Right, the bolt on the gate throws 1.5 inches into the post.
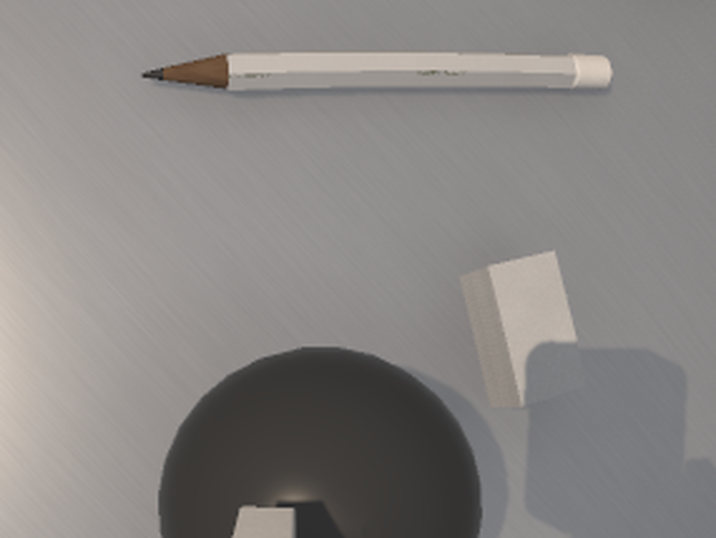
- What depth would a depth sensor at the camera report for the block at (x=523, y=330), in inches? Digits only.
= 7.8
